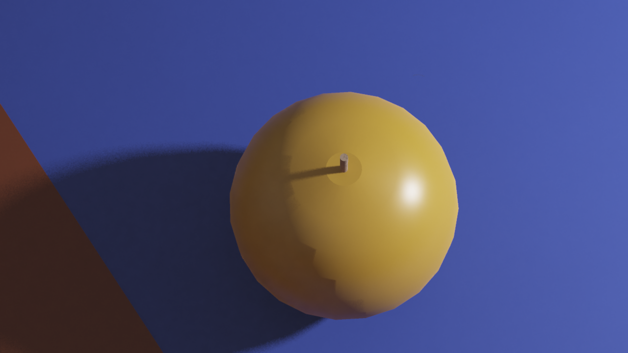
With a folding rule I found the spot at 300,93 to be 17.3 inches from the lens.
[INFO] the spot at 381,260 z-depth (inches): 13.3
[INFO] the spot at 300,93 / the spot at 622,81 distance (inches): 5.8
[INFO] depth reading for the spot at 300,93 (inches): 17.3
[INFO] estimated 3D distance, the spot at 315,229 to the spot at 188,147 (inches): 4.6
